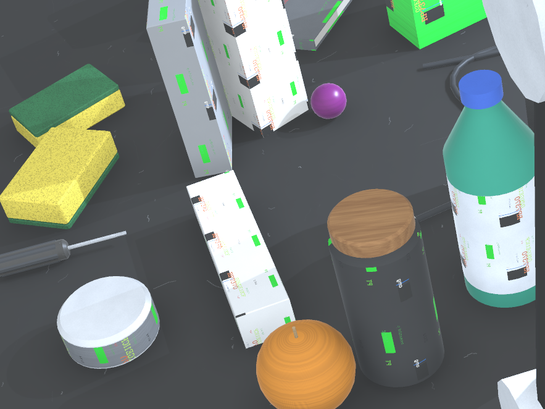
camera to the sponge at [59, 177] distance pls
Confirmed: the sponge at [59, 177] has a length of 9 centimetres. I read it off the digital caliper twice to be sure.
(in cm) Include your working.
Real span = 9.0 cm, as given
Edge pixels: (25, 224), (96, 130)
Apparent span = sqrt((96 - 25)**2 + (224 - 130)**2) = 118 px
Focal length ~ 1320 px
Depth = focal length * real span / apparent span = 1320 * 9.0 / 118 = 100.7 cm
